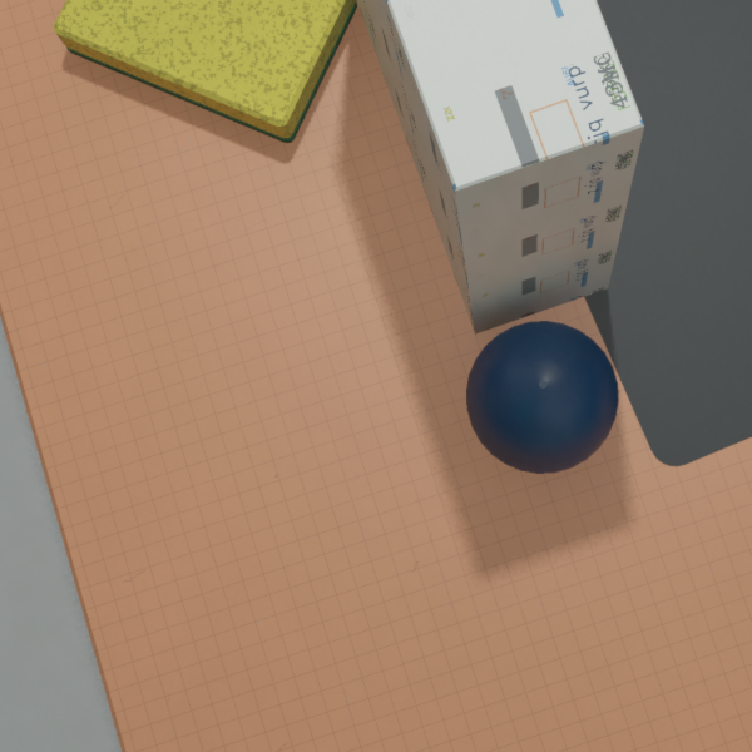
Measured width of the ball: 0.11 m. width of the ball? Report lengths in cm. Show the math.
Physical size ≈ 11.0 cm (given)
There's nothing to calculate: the width is 11.0 cm.
